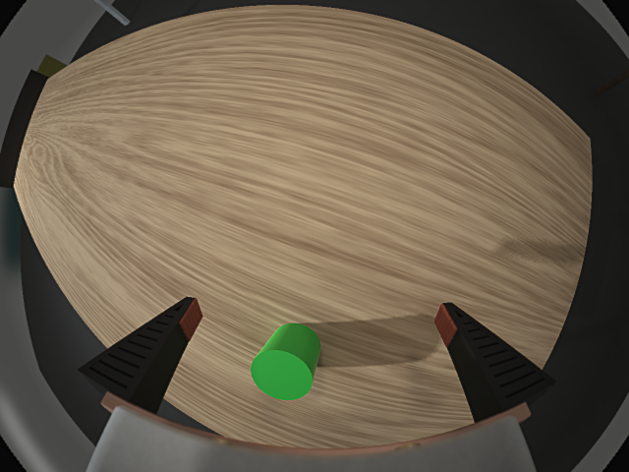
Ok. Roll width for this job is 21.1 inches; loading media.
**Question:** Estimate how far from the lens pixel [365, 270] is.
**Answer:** 6.8 inches

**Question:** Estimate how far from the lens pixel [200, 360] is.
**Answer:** 7.7 inches

